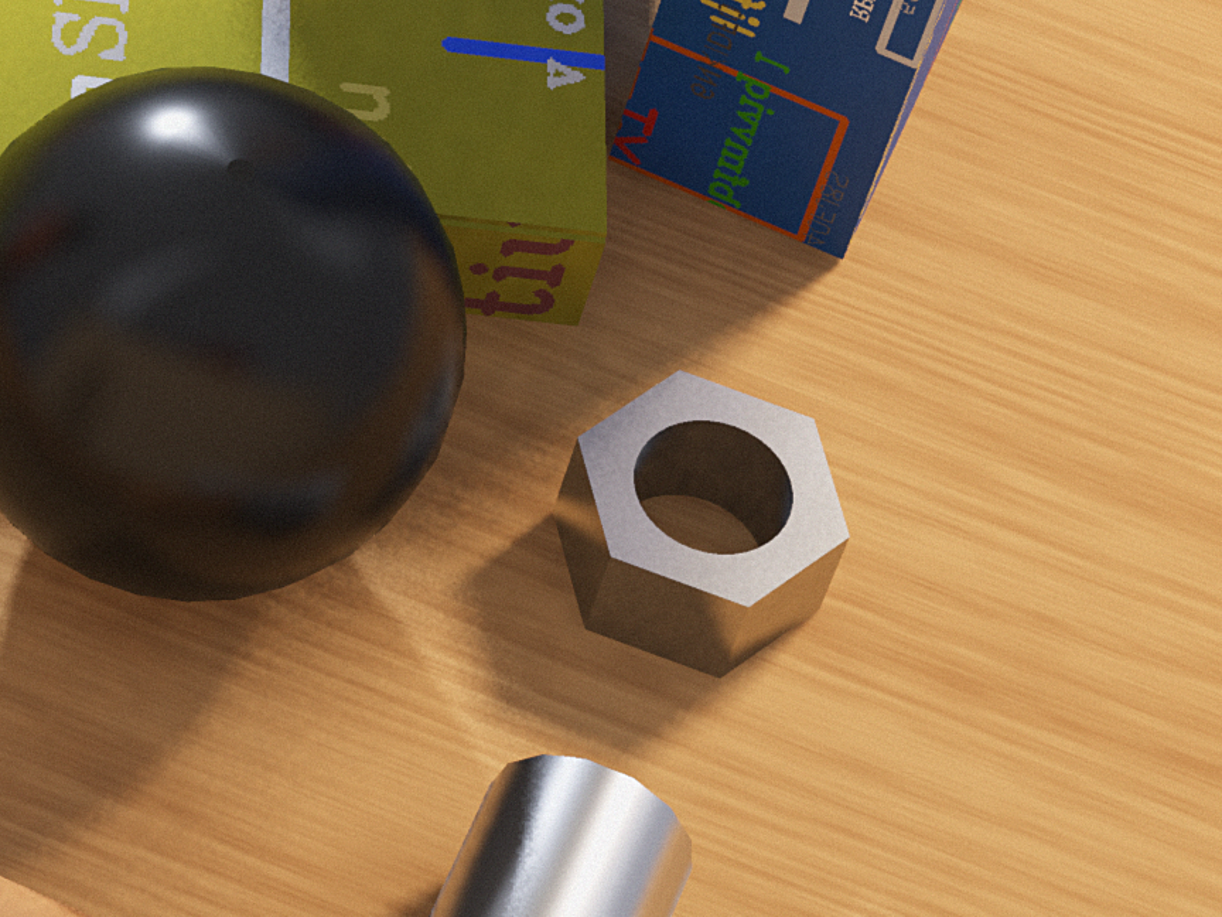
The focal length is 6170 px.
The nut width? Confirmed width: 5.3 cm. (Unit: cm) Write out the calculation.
True span ≈ 5.3 cm (from the question)
No estimate is needed, so the answer is 5.3 cm.
